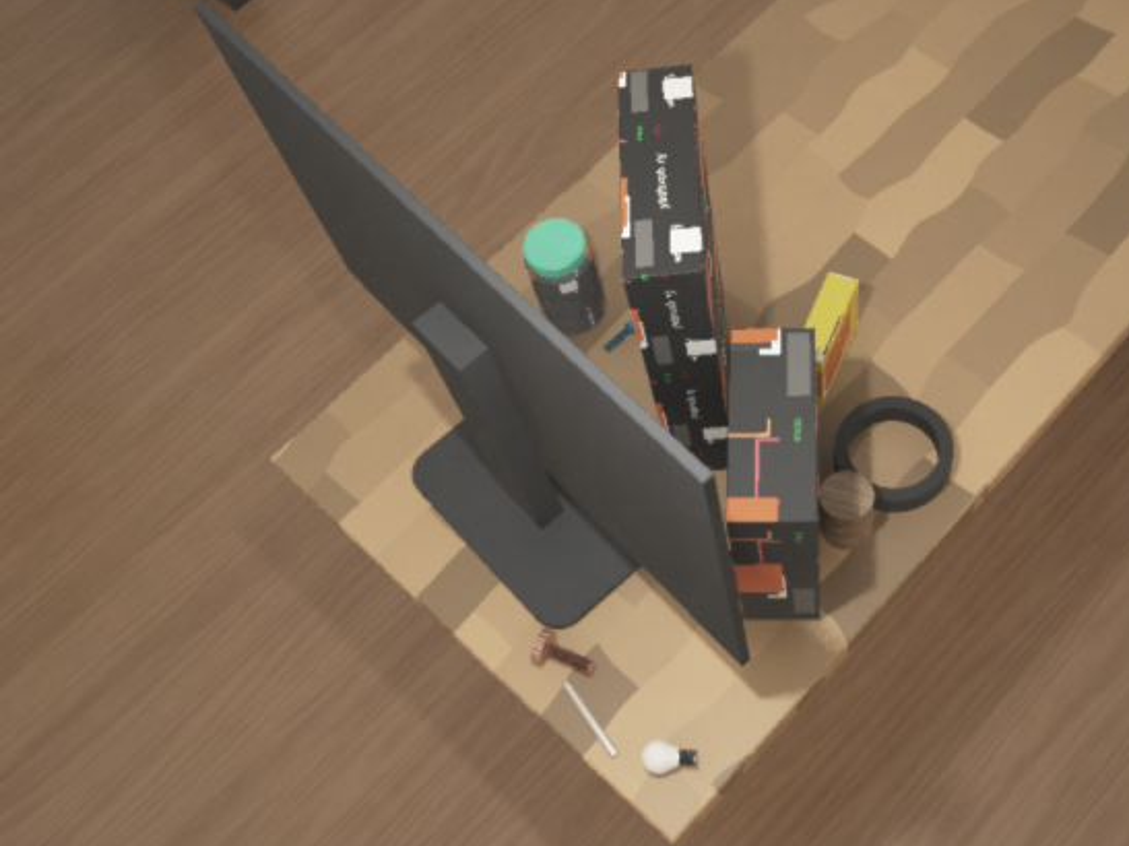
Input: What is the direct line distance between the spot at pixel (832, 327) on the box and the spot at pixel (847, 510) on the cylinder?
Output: Approx. 0.17 m.
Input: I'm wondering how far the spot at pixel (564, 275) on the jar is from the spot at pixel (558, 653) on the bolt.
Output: Approx. 0.33 m.
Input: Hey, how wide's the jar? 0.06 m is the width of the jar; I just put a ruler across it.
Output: 0.06 m.
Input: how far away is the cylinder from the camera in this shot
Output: Approx. 1.03 m.
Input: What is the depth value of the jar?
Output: Approx. 1.13 m.
